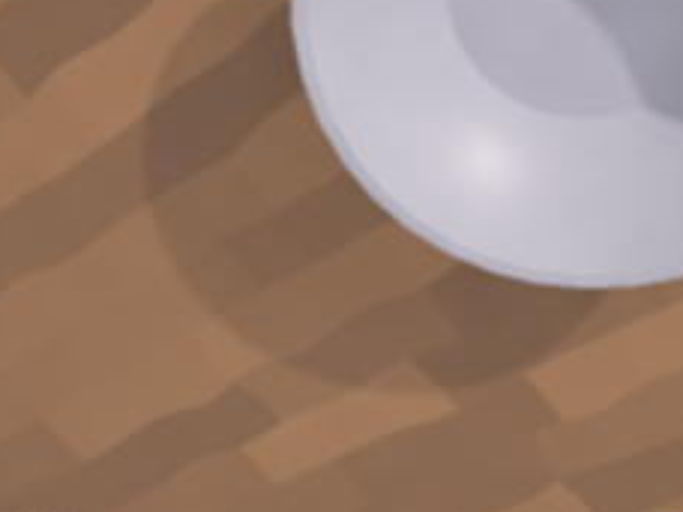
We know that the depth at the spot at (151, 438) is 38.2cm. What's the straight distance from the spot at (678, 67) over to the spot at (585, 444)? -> Straight line: 14.9cm.
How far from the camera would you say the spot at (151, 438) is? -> The stated value is 38.2cm.
